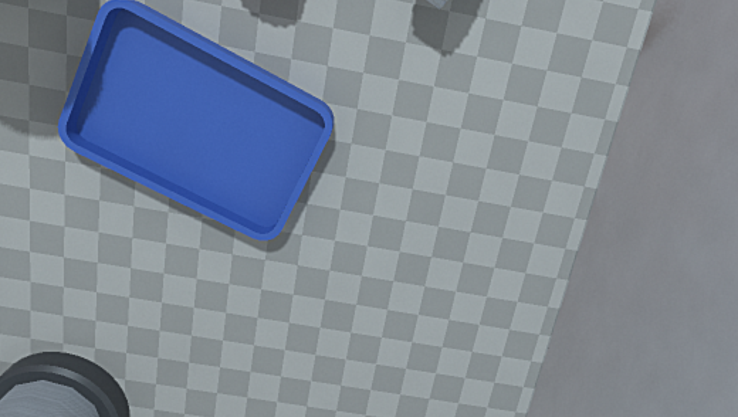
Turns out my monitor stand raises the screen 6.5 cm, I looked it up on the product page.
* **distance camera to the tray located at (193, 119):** 36.8 cm
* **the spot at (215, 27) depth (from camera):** 35.7 cm
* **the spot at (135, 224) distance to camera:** 39 cm
